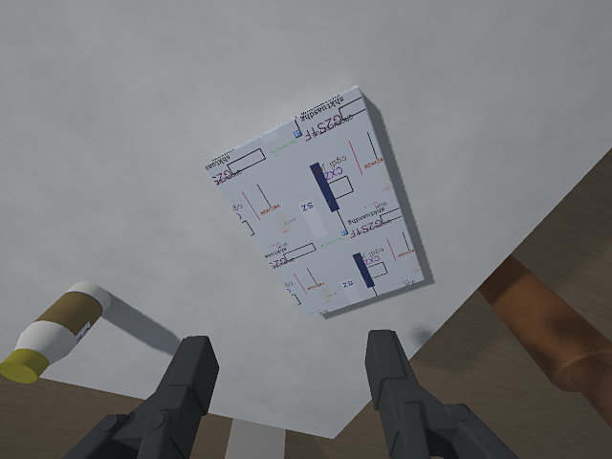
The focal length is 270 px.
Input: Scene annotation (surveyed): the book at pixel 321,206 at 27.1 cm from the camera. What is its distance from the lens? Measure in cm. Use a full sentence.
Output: The range from the camera to the book at pixel 321,206 is 27.1 cm.
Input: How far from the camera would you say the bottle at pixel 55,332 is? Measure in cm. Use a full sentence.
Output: The z-distance from the camera to the bottle at pixel 55,332 is 29 cm.
